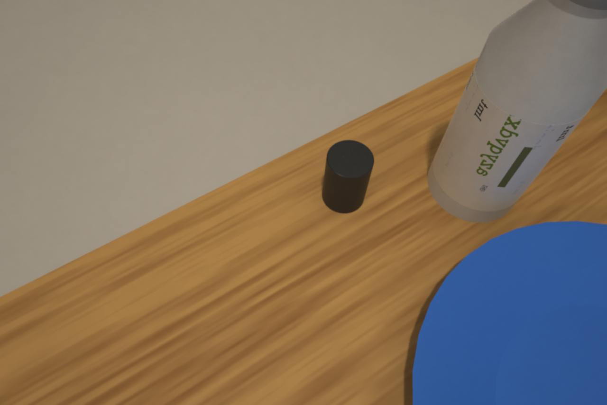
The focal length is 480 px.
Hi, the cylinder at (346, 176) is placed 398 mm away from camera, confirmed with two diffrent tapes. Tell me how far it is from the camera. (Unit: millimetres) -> The camera depth at the cylinder at (346, 176) is 398 mm.
